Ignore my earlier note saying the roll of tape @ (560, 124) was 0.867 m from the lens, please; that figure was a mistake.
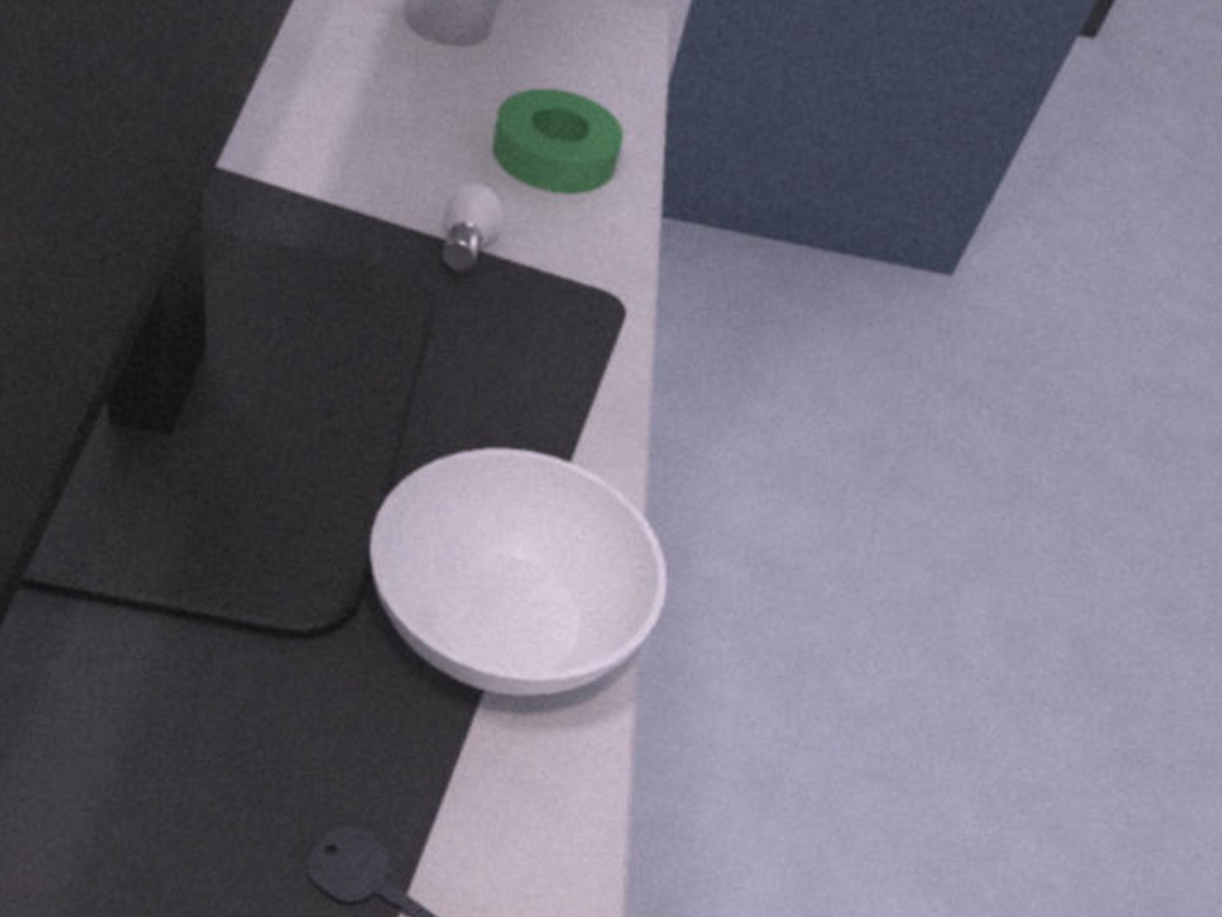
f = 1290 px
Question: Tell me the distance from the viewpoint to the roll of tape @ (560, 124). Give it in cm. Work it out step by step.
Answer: Actual span ≈ 6.7 cm
Edge pixels: (494, 128), (619, 153)
Span in pixels = √((619 − 494)² + (153 − 128)²) = 127 px
Depth = focal length × actual span ÷ span in pixels = 1290 × 6.7 ÷ 127 = 68.1 cm
